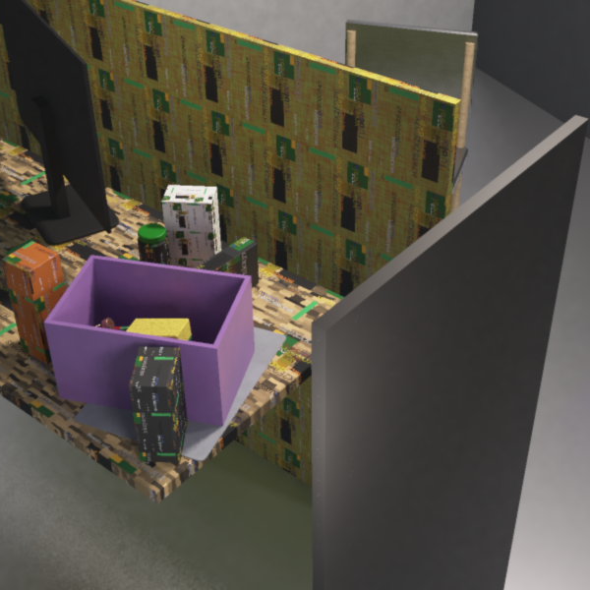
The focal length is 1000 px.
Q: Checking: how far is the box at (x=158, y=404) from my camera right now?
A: 5.1 feet.
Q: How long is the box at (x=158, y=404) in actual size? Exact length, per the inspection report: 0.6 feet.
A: 0.6 feet.
